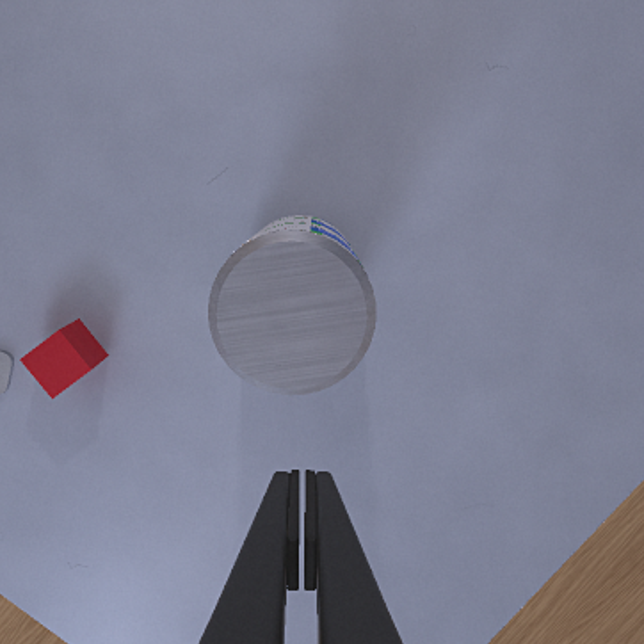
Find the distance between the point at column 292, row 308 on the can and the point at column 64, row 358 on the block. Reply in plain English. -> I'd say 6.6 inches.
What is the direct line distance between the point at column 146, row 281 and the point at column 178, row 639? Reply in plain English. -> They're about 9.1 inches apart.
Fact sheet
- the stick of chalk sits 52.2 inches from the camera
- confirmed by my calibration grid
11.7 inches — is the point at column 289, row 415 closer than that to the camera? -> No.
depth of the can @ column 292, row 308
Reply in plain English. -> Maybe 9.1 inches.
